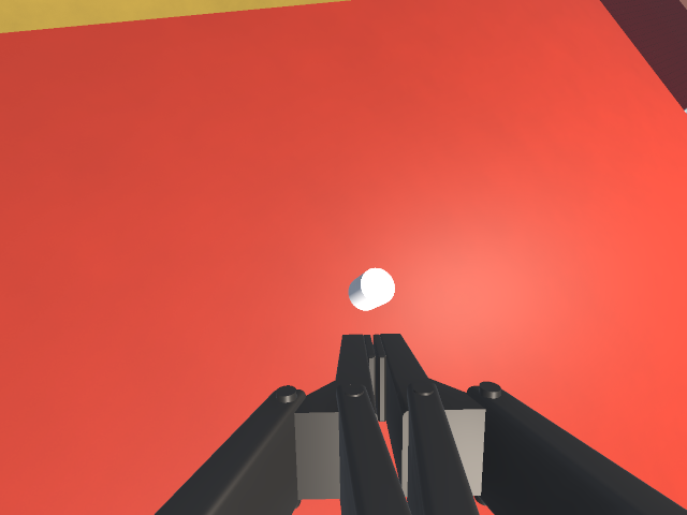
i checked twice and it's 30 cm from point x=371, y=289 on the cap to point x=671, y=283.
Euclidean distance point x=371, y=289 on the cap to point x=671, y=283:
30 cm
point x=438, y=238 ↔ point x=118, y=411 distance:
19.5 cm
